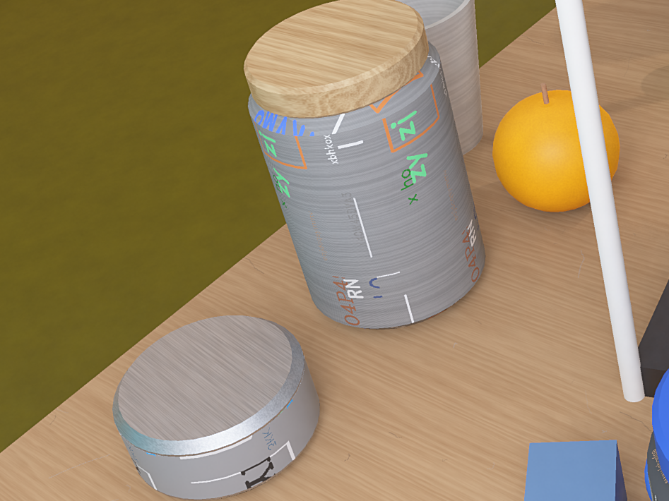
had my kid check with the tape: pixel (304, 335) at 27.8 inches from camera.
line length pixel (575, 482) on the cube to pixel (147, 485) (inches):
8.6
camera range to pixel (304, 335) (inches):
27.8
